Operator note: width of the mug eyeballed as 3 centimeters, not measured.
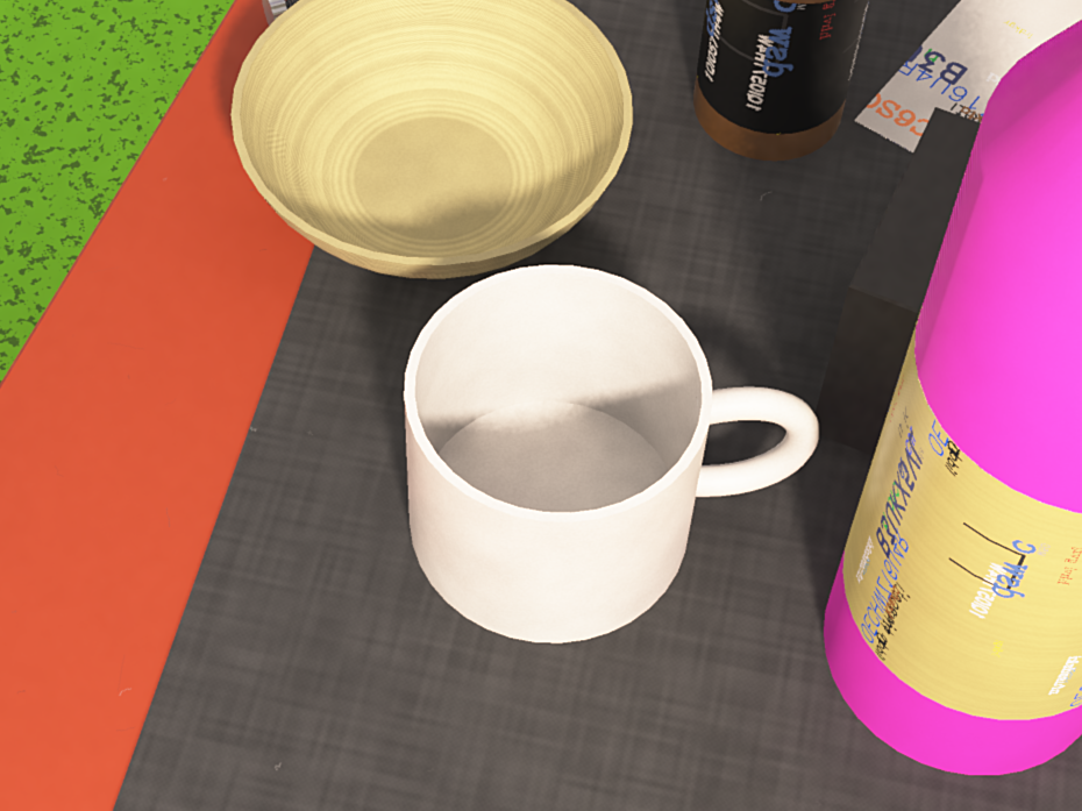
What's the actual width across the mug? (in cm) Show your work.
Distance from the camera ≈ 62.5 cm
Edges: (424, 570), (686, 326)
Apparent size = √((686 − 424)² + (570 − 326)²) = 358 px
Focal length ≈ 2030 px
Actual size = distance from the camera × apparent size / focal length = 62.5 × 358 / 2030 = 11.0 cm
